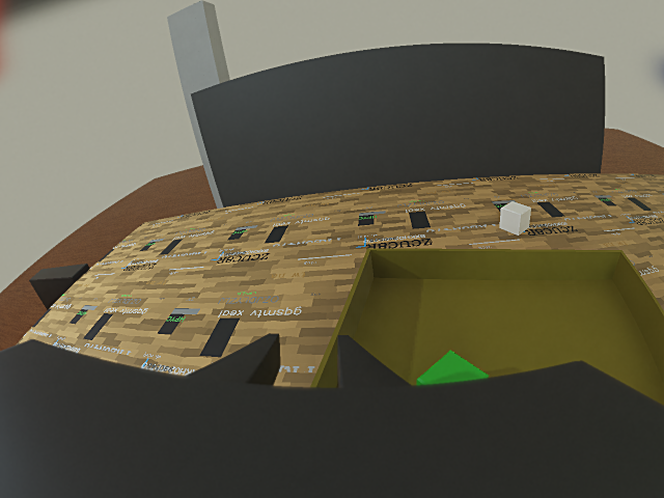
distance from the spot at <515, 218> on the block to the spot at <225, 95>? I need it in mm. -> 753 mm
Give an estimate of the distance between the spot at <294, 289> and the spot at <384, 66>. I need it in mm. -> 627 mm
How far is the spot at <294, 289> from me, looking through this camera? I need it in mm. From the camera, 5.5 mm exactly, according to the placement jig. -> It looks closer to 263 mm, so I'd double-check that 5.5 mm.
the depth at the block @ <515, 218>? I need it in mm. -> 264 mm
